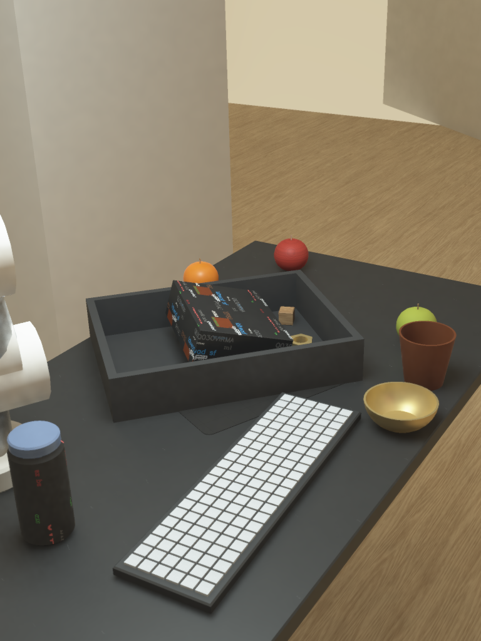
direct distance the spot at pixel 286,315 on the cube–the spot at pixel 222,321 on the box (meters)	0.21
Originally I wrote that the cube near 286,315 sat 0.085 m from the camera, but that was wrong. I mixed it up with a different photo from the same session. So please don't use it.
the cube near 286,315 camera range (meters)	1.523
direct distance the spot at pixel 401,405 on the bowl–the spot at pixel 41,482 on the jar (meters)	0.557
